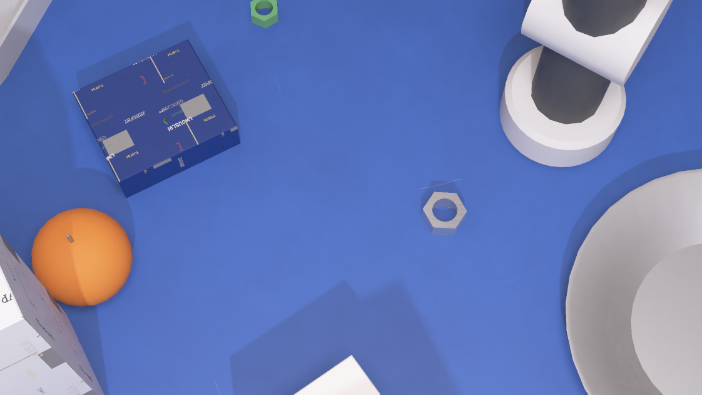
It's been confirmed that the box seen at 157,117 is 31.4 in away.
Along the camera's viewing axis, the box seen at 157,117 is 31.4 in out.
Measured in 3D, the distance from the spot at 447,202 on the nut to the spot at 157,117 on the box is 8.7 in.
